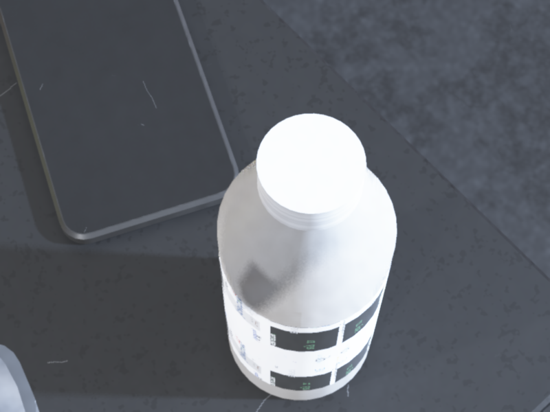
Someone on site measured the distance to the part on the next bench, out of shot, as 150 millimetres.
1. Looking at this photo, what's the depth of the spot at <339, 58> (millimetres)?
1256 millimetres
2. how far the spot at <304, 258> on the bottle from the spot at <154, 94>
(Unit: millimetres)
179 millimetres
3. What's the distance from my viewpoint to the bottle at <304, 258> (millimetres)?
369 millimetres
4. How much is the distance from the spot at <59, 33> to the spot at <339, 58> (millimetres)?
738 millimetres
